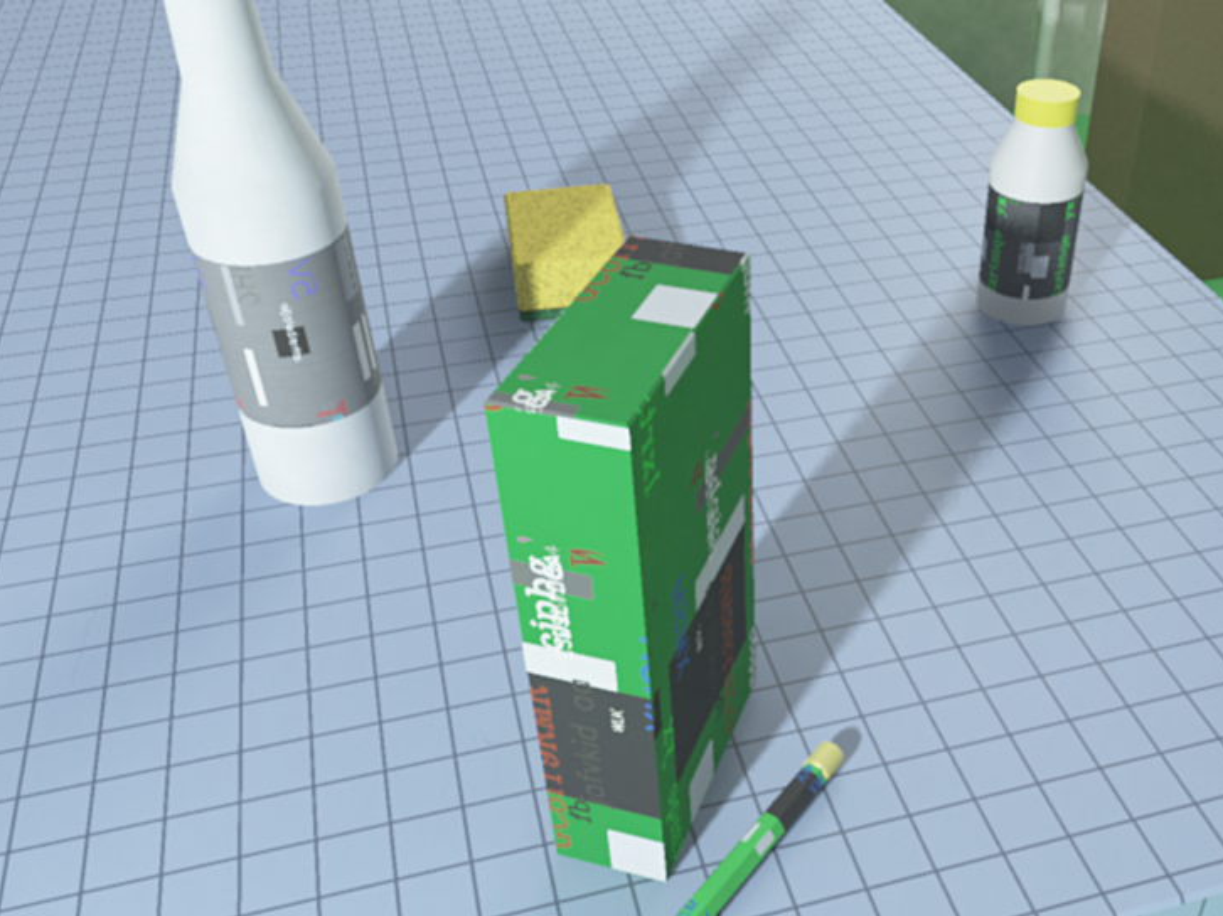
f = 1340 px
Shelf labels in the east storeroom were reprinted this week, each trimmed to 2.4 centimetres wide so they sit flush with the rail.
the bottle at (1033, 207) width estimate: 4.7 centimetres
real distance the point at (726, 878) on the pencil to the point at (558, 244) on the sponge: 39.8 centimetres
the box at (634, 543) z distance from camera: 34.1 centimetres
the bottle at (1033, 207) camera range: 66.8 centimetres
